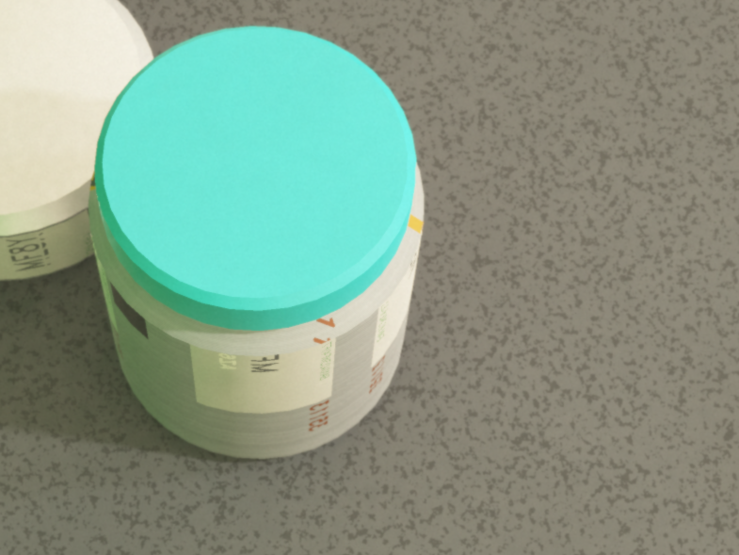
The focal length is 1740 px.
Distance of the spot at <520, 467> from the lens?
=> 455mm
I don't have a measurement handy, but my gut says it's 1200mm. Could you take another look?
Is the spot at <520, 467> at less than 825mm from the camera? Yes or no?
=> Yes
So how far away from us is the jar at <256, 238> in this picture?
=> 373mm
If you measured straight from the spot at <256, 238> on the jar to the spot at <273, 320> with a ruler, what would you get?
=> 18mm
